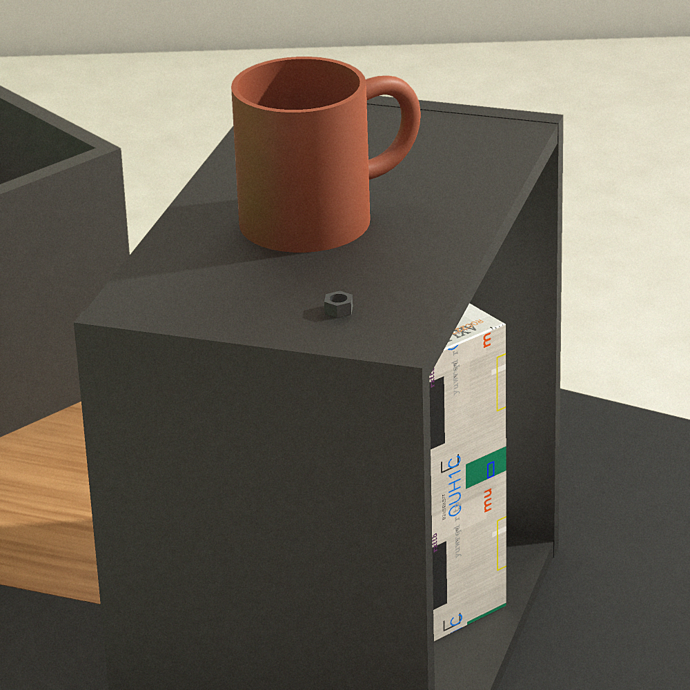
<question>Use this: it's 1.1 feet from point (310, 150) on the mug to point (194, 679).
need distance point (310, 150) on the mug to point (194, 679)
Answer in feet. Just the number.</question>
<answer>1.1</answer>
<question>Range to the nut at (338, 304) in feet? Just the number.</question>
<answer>4.9</answer>
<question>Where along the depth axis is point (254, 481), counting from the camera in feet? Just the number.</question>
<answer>5</answer>
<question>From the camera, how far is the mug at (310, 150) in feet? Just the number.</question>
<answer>5</answer>
